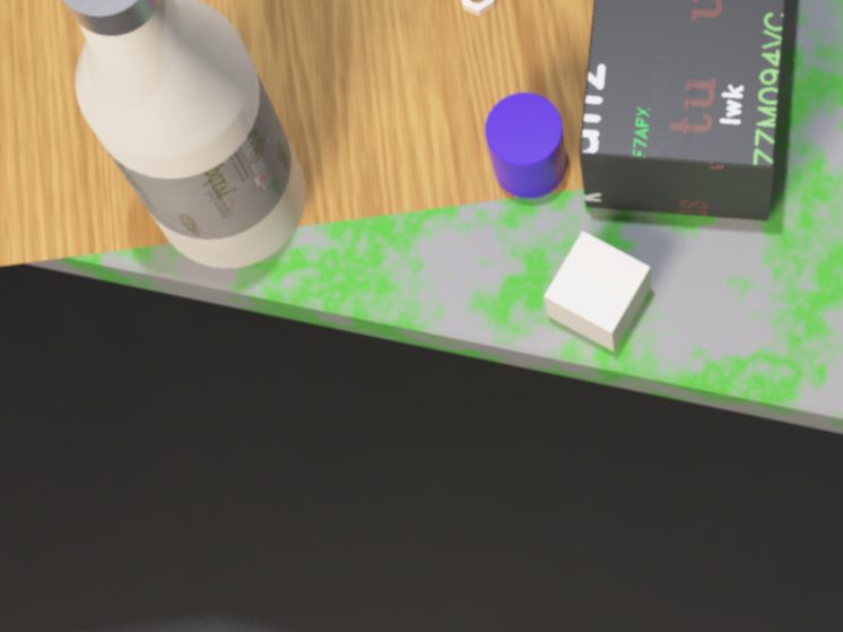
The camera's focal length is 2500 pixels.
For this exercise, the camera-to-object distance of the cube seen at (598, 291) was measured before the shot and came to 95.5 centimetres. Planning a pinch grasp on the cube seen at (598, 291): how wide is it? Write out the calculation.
Distance = 95.5 cm (as stated)
Edges: (560, 269), (635, 312)
Span in the image = √((635 - 560)² + (312 - 269)²) = 86 px
Real span = distance · span in the image / focal length = 95.5 · 86 / 2500 = 3.3 cm
